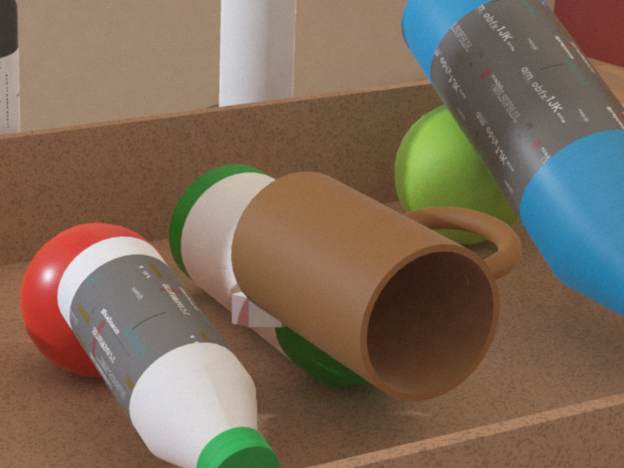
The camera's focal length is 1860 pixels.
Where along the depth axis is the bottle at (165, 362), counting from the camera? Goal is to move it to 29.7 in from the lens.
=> Measured from the camera, the bottle at (165, 362) is 29.5 in away.
